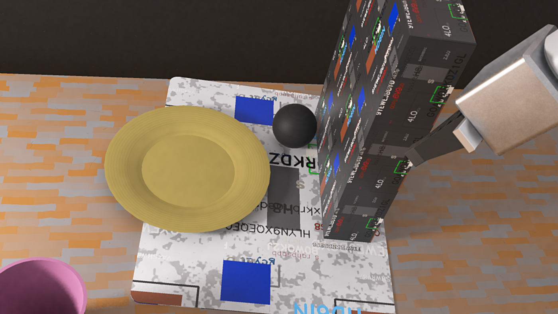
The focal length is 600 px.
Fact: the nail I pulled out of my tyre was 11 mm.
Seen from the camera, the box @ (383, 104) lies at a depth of 525 mm.
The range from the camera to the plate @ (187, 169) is 714 mm.
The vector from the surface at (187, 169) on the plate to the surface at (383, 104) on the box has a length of 282 mm.
